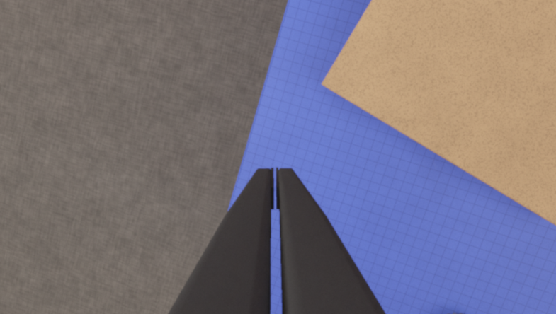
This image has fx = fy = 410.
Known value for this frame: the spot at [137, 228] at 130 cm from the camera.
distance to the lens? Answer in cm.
That's 130 cm.
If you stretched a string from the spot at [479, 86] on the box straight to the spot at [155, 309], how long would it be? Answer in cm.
I get 128.6 cm.
